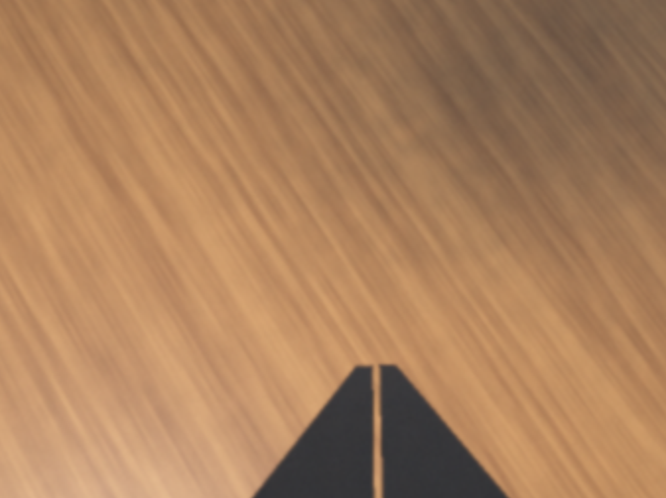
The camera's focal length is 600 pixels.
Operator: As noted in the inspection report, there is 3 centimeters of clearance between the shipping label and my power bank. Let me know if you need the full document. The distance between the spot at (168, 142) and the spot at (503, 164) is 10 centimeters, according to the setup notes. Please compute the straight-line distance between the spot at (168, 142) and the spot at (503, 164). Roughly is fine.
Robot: 10 centimeters.
